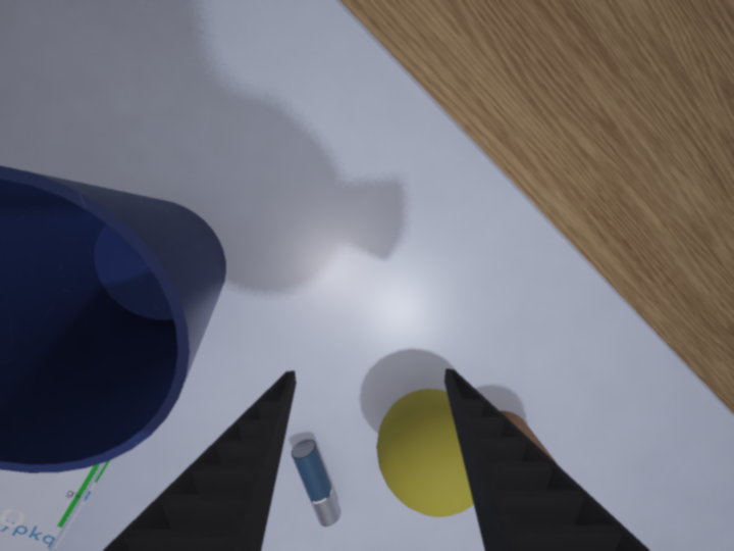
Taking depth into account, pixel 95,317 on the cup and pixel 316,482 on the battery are 13.7 centimeters apart.
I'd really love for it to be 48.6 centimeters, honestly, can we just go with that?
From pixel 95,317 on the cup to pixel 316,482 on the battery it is 13.7 centimeters.
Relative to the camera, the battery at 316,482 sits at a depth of 19.6 centimeters.
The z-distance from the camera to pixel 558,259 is 18.8 centimeters.
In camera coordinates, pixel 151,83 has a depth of 15.1 centimeters.
